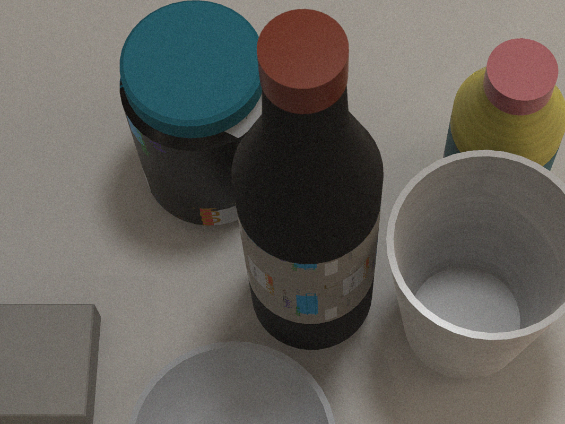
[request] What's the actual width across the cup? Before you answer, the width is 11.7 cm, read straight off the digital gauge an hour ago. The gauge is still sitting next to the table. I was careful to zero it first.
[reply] 11.7 cm.
